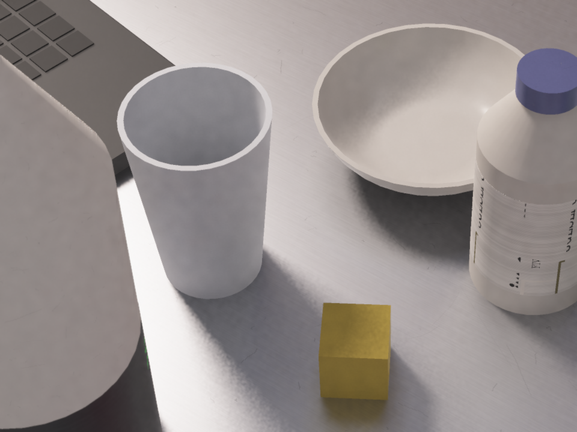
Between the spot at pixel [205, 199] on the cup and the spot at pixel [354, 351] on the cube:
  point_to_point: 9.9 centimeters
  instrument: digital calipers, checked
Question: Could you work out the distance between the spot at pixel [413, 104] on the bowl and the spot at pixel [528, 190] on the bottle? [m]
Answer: 0.177

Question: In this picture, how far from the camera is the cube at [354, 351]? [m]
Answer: 0.723

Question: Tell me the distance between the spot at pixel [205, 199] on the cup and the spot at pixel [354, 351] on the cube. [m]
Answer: 0.099

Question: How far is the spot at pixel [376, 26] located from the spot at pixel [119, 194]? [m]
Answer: 0.195

